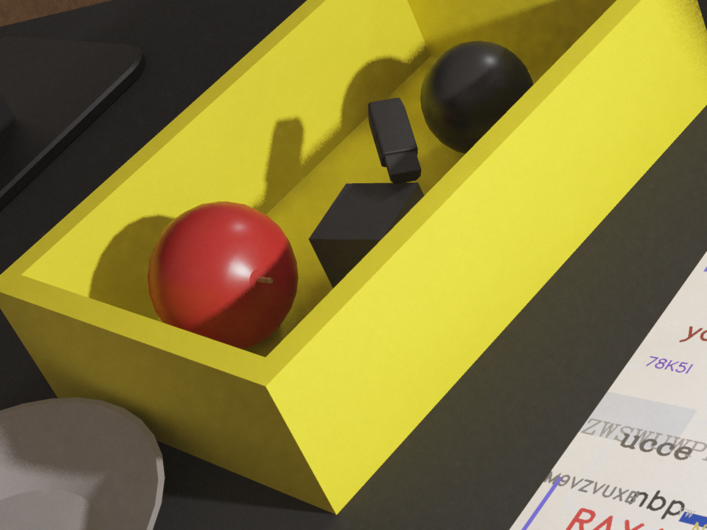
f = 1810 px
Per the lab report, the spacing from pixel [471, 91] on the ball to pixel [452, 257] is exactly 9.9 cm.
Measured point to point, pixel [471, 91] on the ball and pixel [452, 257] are 9.9 cm apart.
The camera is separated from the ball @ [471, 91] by 66.1 cm.
